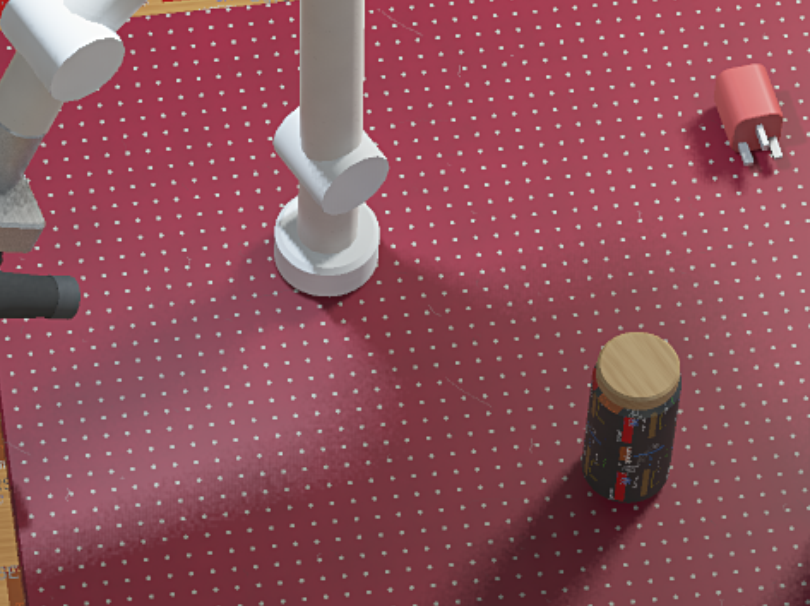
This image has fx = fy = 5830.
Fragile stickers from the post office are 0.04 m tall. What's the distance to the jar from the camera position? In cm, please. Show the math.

Actual span ≈ 6.1 cm
Edges: (587, 412), (675, 422)
Span in pixels = √((675 - 587)² + (422 - 412)²) = 89 px
Depth = focal length · actual span / span in pixels = 5830 · 6.1 / 89 = 399.6 cm
